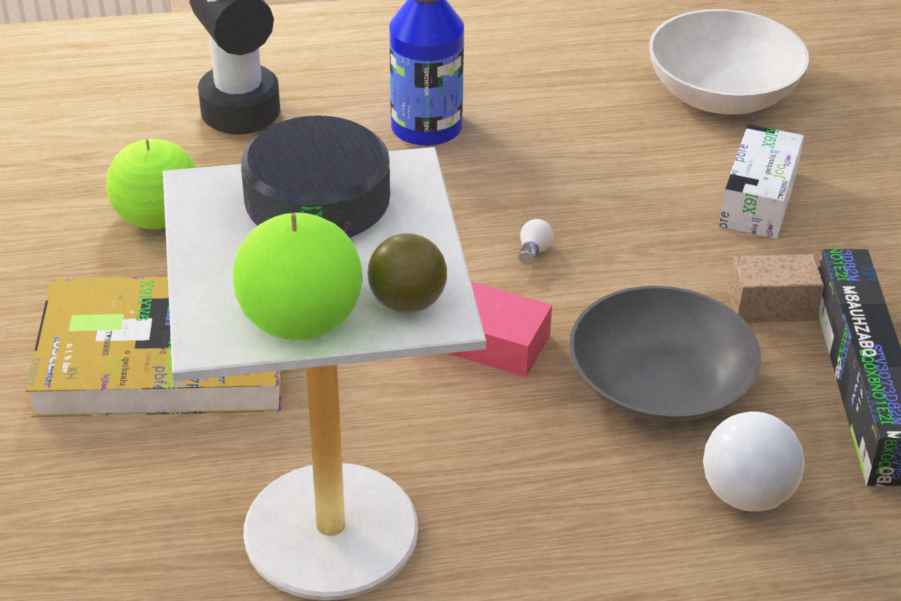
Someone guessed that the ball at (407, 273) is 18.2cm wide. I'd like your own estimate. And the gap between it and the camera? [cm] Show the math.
Physical size ≈ 4.2 cm
Edge pixels: (367, 273), (446, 273)
Apparent size = 446 - 367 = 79 px
Focal length ≈ 1590 px
Distance = focal length × physical size / apparent size = 1590 × 4.2 / 79 = 84.5 cm
